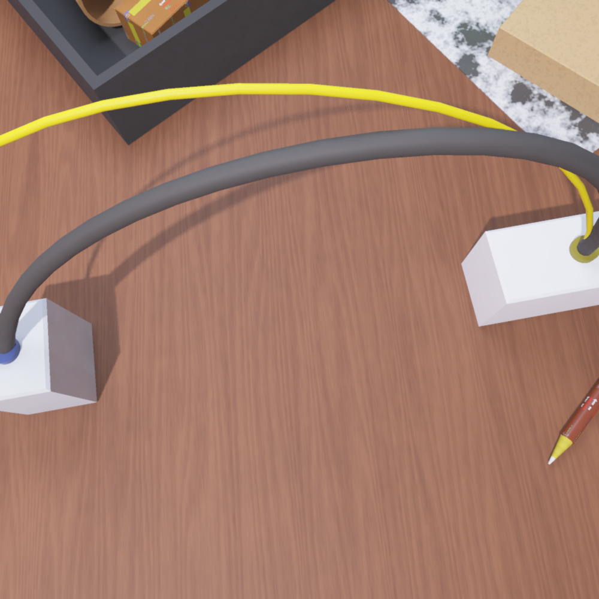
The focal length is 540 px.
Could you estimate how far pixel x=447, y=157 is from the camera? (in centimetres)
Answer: around 46 centimetres
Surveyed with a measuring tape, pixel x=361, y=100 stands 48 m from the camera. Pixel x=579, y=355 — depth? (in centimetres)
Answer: around 40.9 centimetres
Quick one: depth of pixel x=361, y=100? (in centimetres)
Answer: About 47.8 centimetres, going by the photo. Is 48 m a typo?
